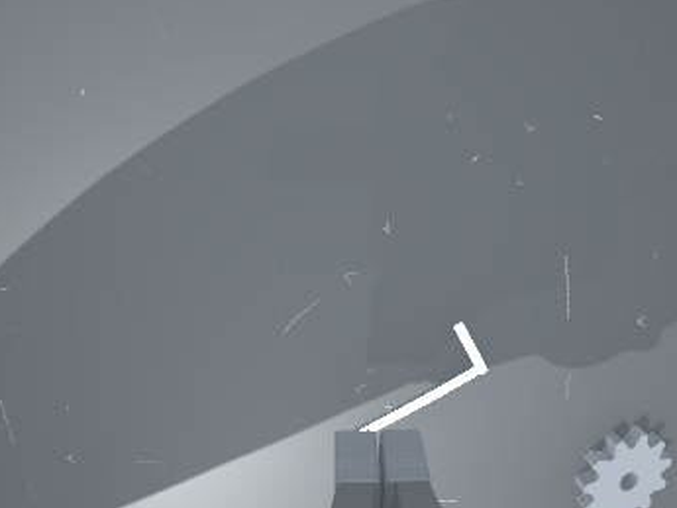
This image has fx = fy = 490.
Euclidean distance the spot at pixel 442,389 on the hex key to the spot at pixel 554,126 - 3 inches
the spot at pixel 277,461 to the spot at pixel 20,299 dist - 4 inches
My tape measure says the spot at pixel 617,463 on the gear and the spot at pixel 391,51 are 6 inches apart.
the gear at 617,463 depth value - 5 inches
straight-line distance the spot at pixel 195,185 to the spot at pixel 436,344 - 3 inches
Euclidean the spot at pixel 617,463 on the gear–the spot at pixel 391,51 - 6 inches
